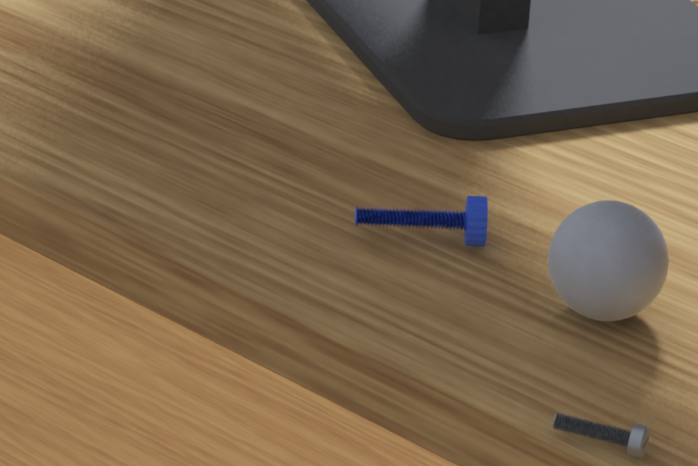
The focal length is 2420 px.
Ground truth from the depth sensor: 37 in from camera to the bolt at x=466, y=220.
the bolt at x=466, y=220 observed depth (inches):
37
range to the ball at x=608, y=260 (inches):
34.4
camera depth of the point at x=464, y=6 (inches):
43.7
